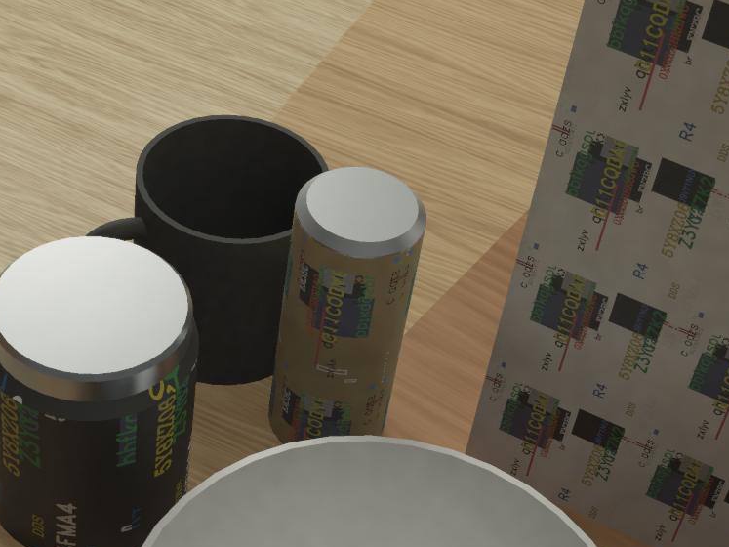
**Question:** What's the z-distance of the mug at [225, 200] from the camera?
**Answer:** 78.5 cm.

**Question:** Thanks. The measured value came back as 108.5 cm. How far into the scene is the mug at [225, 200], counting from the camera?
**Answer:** 108.5 cm.

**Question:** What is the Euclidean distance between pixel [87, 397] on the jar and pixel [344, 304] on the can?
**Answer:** 15.6 cm.

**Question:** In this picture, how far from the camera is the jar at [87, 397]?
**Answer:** 83.1 cm.

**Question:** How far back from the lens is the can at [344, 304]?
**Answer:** 90.3 cm.

